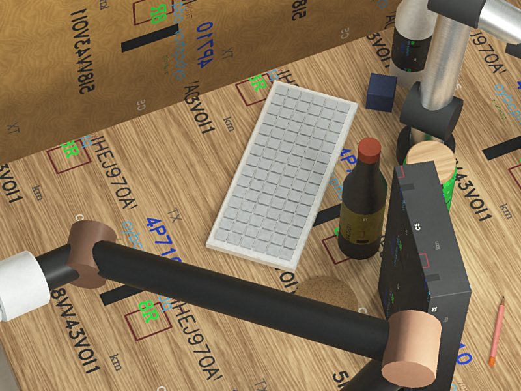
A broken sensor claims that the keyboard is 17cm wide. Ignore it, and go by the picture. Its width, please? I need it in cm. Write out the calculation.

Depth ≈ 259.7 cm
Opposite edges: (241, 159), (325, 191)
Apparent size = √((325 - 241)² + (191 - 159)²) = 90 px
Focal length ≈ 1830 px
Actual size = depth · apparent size / focal length = 259.7 · 90 / 1830 = 12.8 cm
